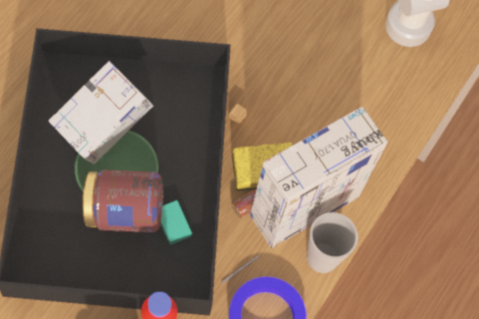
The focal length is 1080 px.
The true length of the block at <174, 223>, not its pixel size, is 0.05 m.
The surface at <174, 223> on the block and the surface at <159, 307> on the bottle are 0.21 m apart.
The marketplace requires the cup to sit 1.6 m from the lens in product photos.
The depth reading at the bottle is 1.4 m.
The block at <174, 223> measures 0.04 m across.
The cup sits 1.57 m from the camera.
